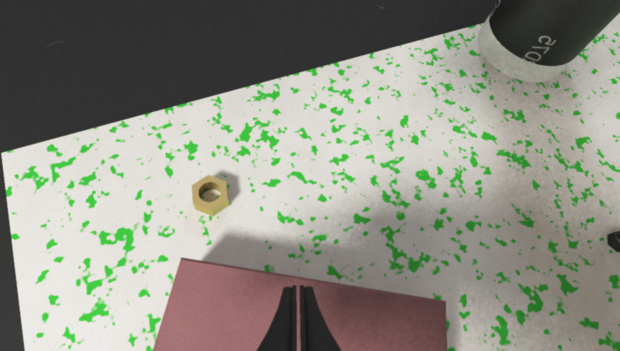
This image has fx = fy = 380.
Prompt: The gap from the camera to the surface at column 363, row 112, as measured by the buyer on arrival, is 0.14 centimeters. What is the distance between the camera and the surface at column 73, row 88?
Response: Estimated at 20.9 centimeters.

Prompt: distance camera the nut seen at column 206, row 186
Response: 18.4 centimeters, roughly.

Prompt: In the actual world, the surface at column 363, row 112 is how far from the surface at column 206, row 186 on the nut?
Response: Approximately 9.8 centimeters.

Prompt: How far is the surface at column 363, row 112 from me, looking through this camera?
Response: Roughly 22 centimeters. The 0.14 centimeters figure must have the wrong number or unit.

